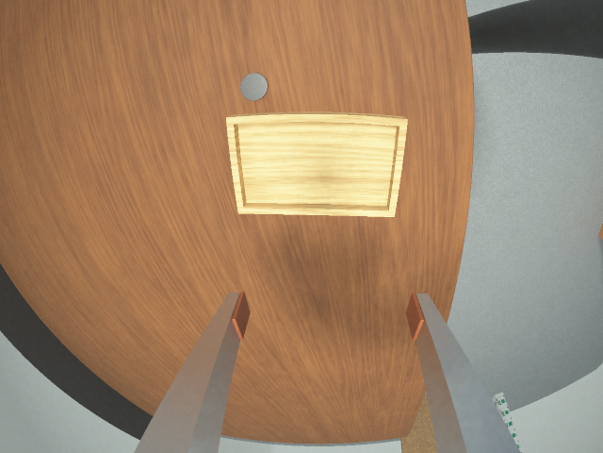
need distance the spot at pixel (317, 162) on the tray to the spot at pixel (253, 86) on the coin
7.4 centimeters.
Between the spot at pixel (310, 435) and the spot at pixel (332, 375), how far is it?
47.3 centimeters.
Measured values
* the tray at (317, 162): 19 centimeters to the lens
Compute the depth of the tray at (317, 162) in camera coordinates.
19 centimeters.
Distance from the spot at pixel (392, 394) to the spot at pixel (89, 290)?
56.3 centimeters.
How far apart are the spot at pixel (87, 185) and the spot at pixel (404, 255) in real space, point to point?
34.1 centimeters.
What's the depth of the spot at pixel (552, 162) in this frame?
68.2 centimeters.
